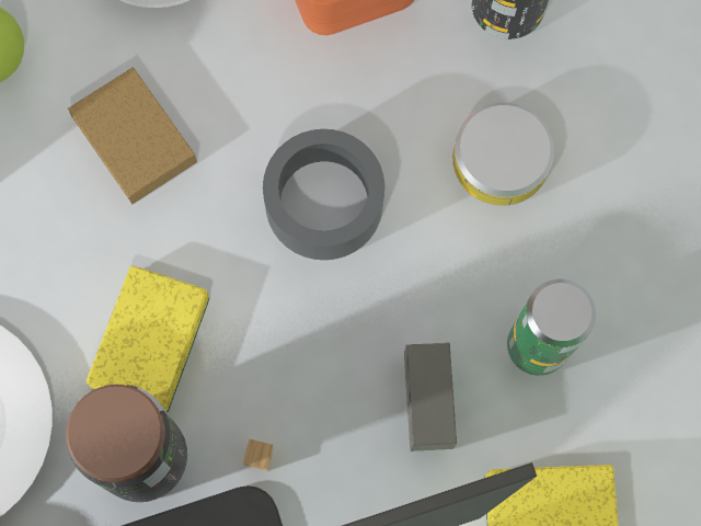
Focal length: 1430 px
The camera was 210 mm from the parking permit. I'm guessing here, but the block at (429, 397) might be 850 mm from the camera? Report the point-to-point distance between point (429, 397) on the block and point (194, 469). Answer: Estimated: 204 mm.
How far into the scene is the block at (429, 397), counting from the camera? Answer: It's roughly 1159 mm from the lens.
